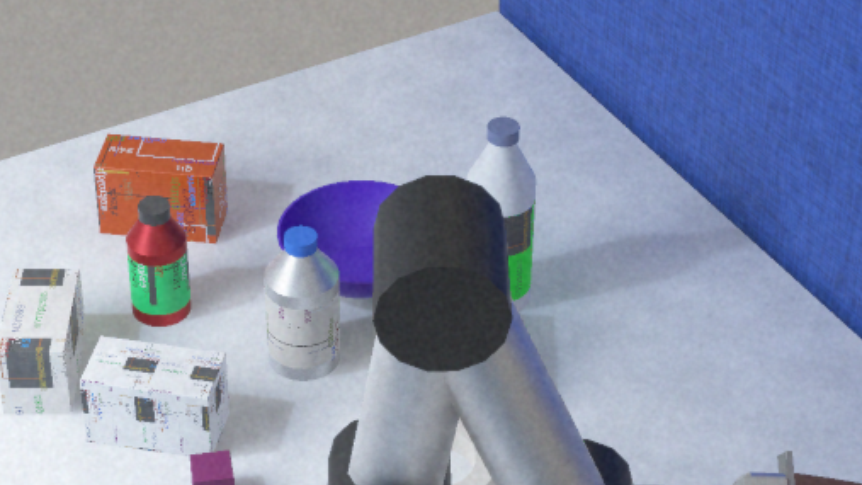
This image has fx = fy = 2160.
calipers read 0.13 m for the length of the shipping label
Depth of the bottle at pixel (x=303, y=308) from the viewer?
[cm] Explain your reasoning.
True size: about 6.7 cm
Opposite edges: (266, 303), (339, 303)
Size in the image = 339 - 266 = 73 px
Depth = focal length * true size / size in the image = 2160 * 6.7 / 73 = 198.2 cm
